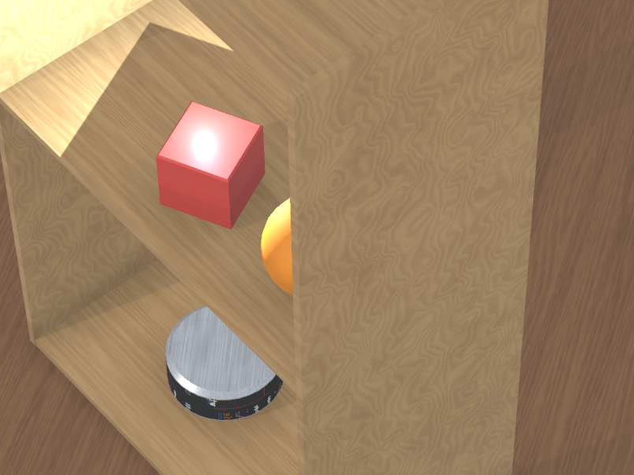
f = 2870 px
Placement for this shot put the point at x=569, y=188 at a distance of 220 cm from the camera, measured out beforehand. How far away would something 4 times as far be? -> 880 cm
